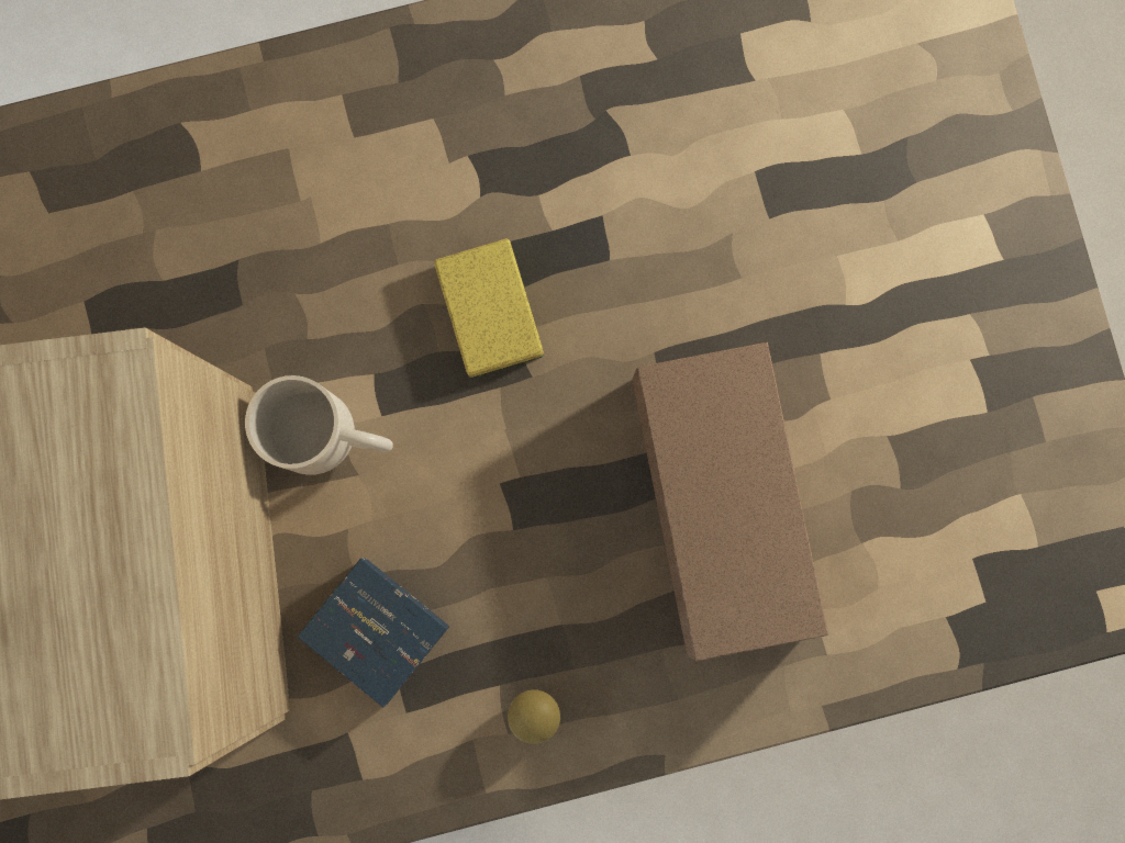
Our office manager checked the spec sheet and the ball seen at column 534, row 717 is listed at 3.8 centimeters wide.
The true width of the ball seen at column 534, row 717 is 3.8 centimeters.
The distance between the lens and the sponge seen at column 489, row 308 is 113.3 centimeters.
